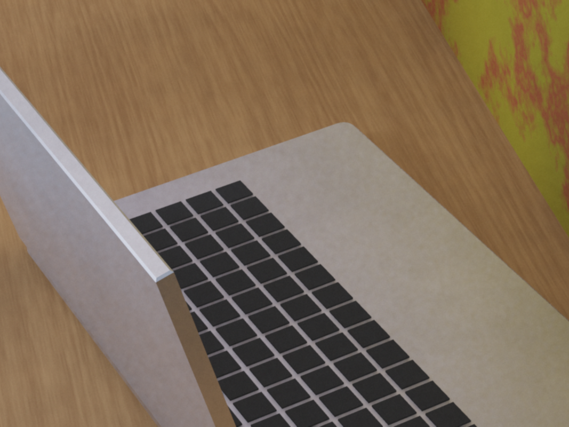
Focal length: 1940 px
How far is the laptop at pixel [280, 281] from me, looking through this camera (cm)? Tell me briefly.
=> Depth: 103.6cm.
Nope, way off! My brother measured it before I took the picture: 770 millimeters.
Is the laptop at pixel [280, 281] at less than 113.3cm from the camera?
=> Yes
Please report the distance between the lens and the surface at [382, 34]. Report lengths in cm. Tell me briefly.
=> 94.1cm from the camera.
